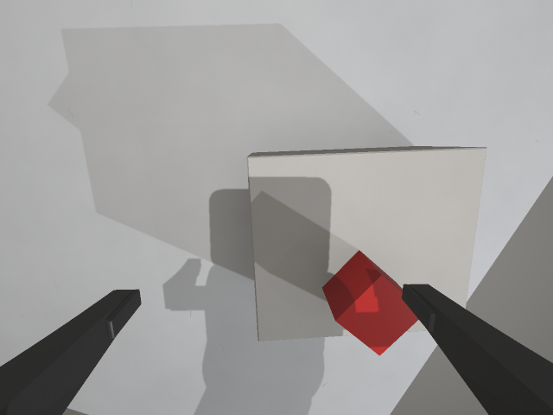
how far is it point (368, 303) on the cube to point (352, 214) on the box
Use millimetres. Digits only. 48
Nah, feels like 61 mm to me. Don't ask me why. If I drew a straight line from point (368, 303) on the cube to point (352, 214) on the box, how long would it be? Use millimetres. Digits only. 48
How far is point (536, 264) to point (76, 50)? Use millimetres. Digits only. 1572
